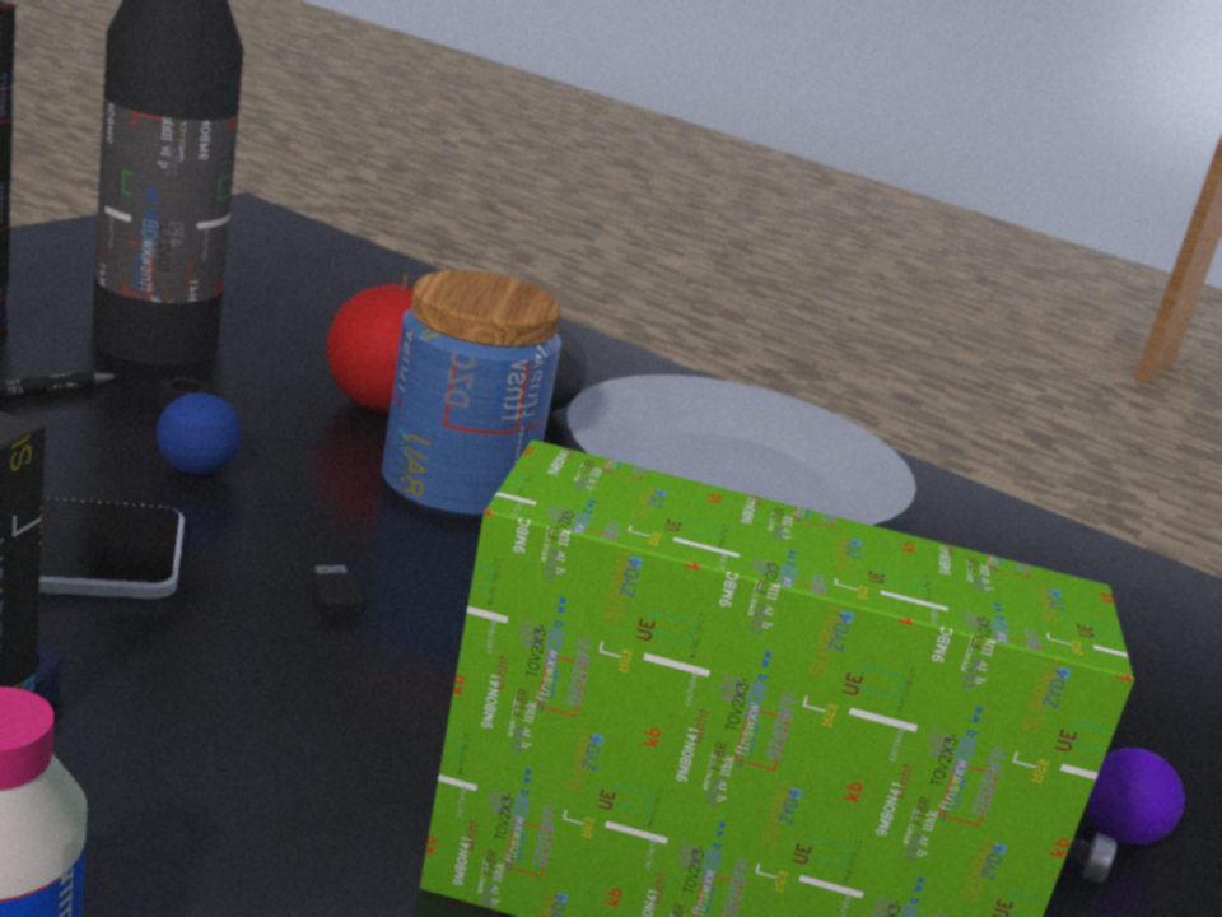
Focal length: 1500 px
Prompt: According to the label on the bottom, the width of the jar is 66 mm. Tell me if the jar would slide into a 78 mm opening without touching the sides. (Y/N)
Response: Y

